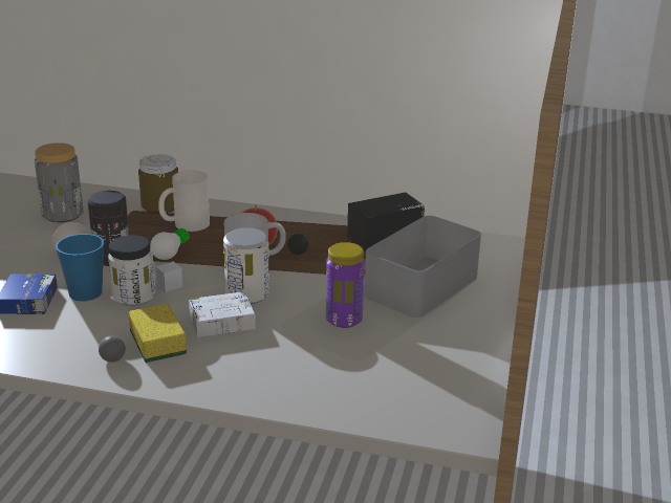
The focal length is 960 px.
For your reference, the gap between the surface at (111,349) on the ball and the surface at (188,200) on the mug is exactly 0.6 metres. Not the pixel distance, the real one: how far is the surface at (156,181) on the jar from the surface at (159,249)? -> 0.3 metres
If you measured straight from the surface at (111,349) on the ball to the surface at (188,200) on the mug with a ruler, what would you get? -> 0.6 metres
